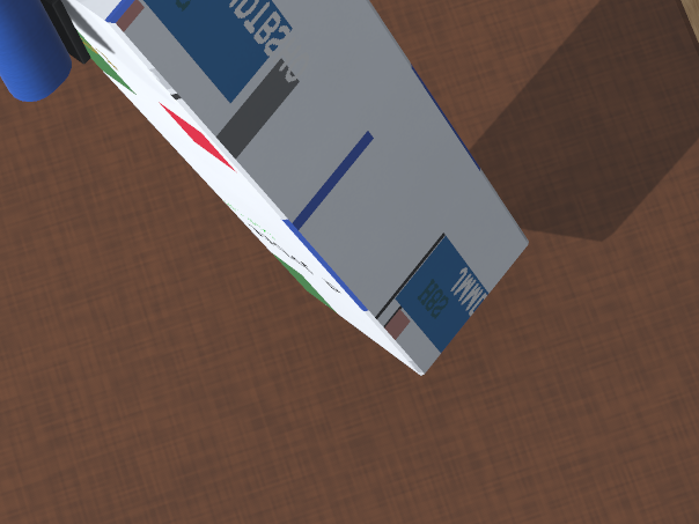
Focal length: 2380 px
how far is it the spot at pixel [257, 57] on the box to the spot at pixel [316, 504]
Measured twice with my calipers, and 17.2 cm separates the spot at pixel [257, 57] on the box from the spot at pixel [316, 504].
17.2 cm

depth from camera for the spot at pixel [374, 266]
51.6 cm

